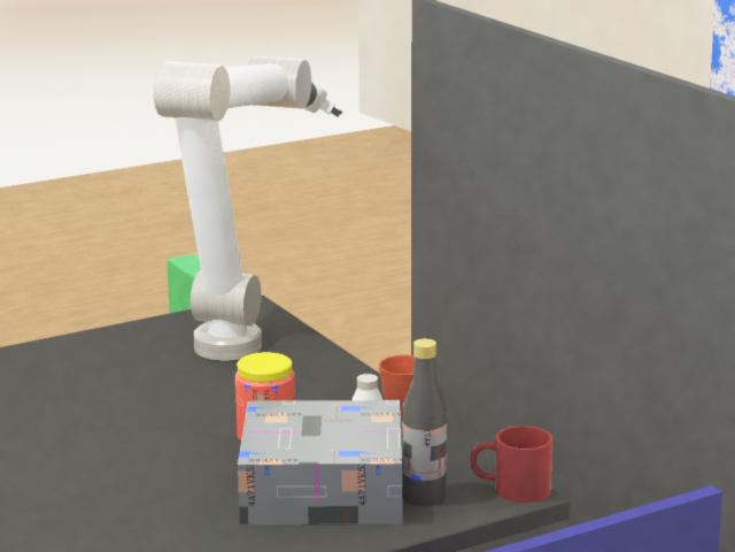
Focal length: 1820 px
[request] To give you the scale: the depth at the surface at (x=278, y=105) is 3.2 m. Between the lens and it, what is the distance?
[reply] 3.2 m
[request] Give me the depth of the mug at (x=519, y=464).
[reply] 2.54 m
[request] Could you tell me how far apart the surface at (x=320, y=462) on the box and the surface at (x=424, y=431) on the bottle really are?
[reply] 0.15 m
